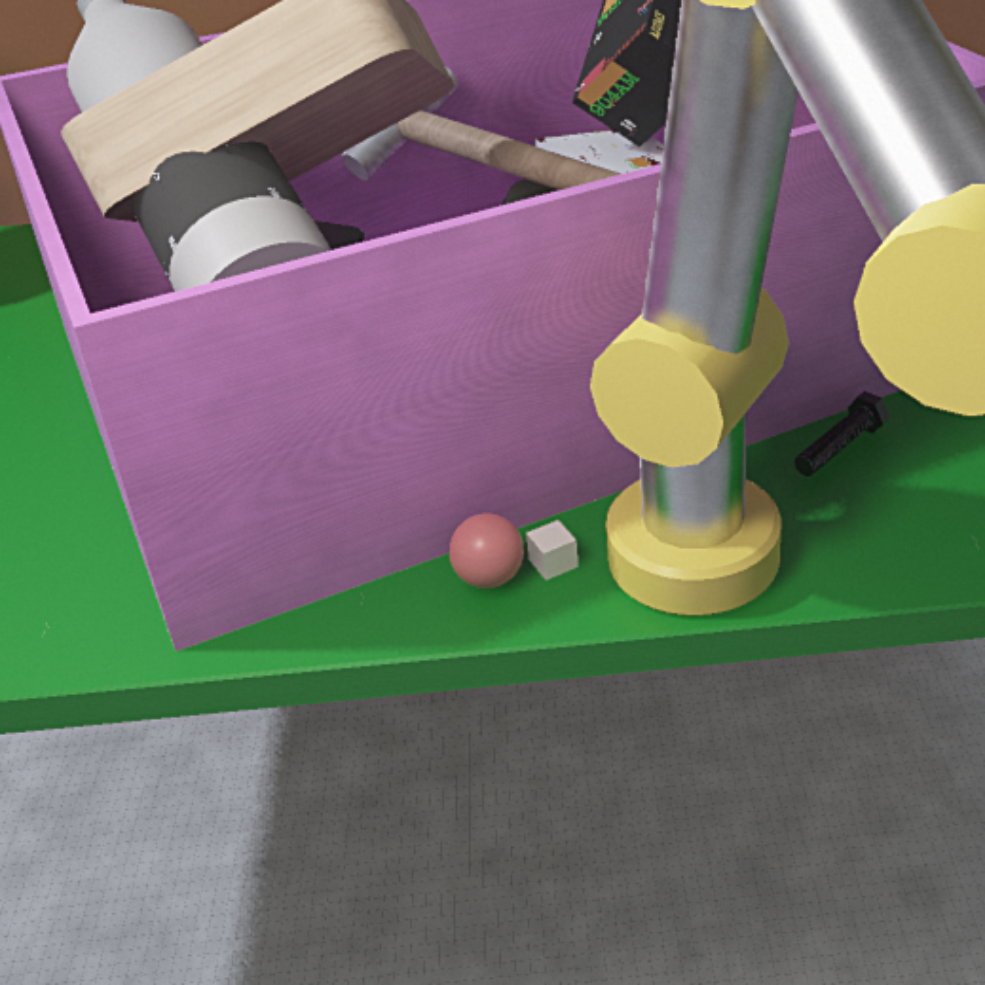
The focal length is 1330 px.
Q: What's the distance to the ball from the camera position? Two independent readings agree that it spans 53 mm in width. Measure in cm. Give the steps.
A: Actual size = 5.3 cm (given)
Endpoints: (450, 551), (522, 551)
Size in the image = 522 - 450 = 72 px
Distance = focal length * actual size / size in the image = 1330 * 5.3 / 72 = 97.9 cm
